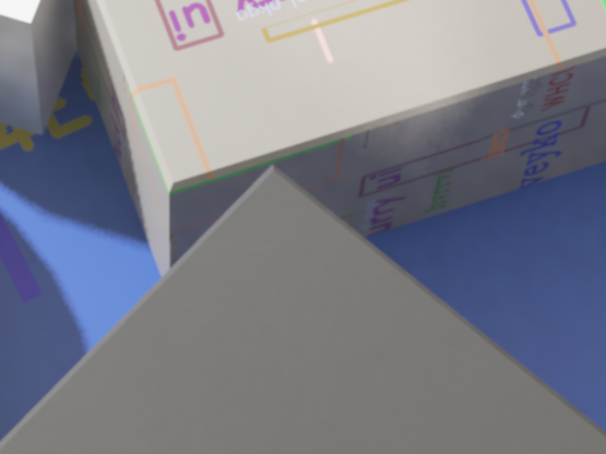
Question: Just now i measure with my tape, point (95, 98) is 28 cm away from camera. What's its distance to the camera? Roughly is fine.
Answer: 28 cm

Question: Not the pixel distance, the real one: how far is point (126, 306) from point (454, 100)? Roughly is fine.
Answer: 4 cm

